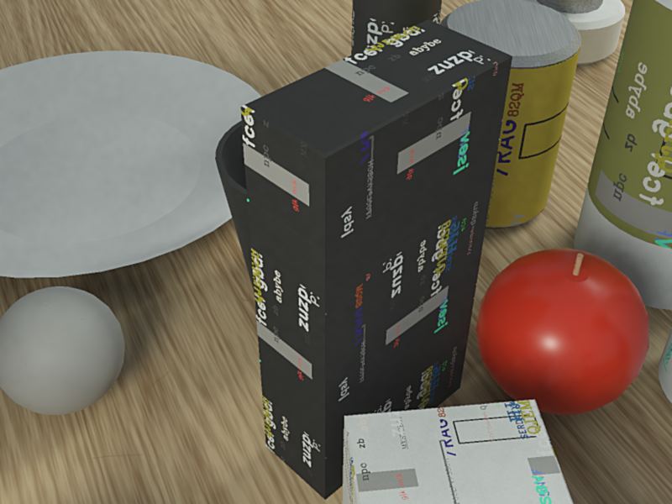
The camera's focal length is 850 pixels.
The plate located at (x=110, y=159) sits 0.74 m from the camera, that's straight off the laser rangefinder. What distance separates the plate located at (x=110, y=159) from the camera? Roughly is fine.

0.74 m

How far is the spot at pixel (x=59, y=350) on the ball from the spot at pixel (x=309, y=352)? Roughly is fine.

About 0.16 m

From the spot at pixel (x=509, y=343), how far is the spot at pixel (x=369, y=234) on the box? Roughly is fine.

About 0.15 m

